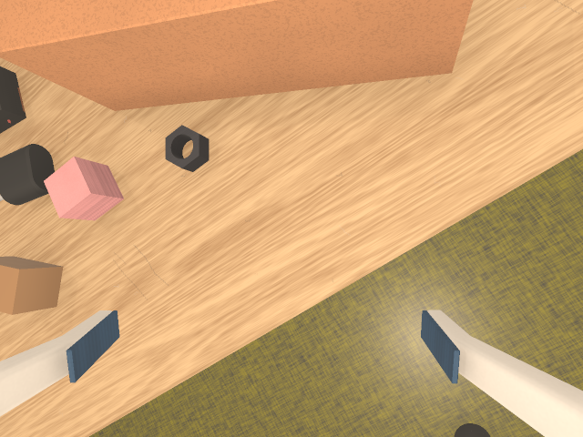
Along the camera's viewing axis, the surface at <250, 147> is 244 millimeters out.
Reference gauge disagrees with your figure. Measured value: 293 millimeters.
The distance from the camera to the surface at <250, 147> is 293 millimeters.
